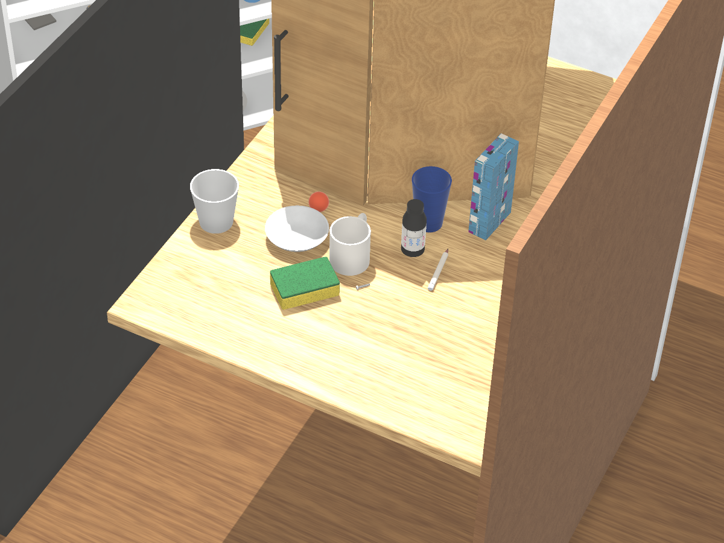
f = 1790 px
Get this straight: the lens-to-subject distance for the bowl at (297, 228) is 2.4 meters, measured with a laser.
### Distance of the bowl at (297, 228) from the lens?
2.4 meters

